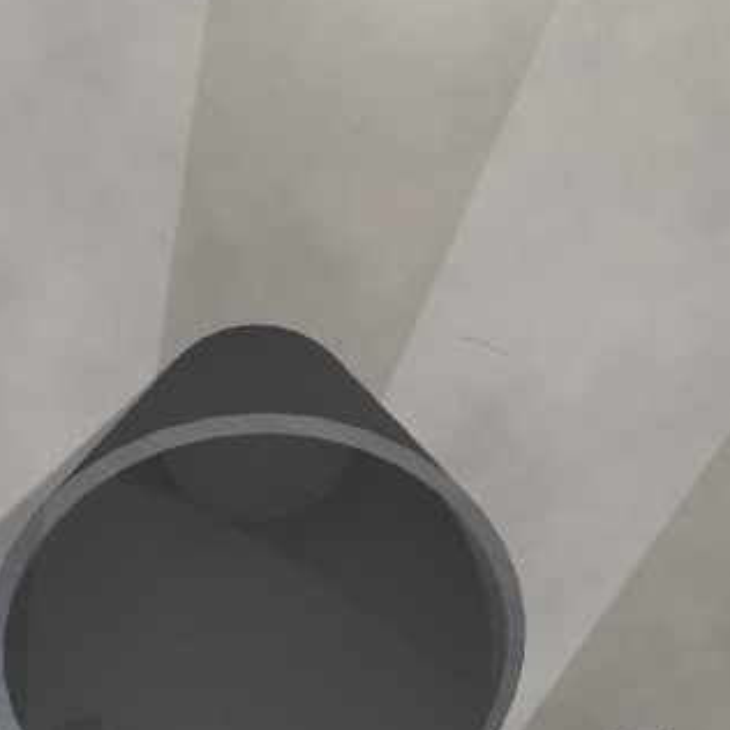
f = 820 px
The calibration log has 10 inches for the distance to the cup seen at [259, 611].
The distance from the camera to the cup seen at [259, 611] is 10 inches.
